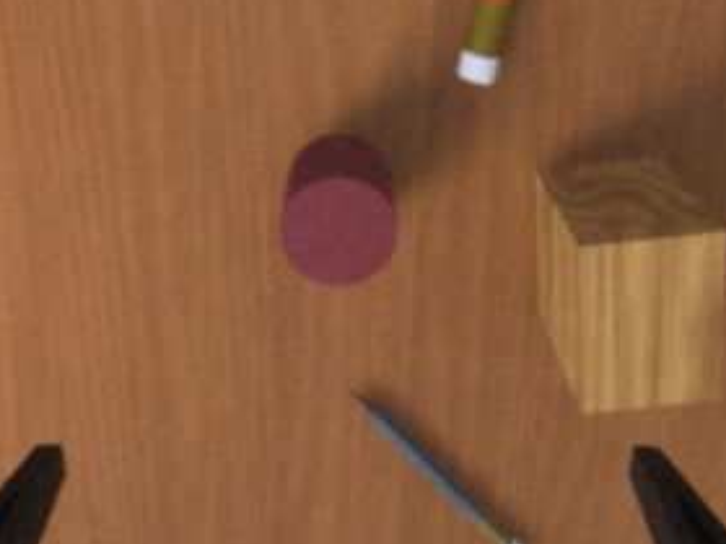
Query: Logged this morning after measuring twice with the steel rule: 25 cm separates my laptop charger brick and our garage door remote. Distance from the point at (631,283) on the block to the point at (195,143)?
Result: Just about 14.8 cm.
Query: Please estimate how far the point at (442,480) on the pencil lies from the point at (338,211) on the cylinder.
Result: That's roughly 14 cm.
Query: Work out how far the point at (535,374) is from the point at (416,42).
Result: Looks like 13.5 cm.
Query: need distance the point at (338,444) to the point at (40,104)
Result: I'd say 16.9 cm.
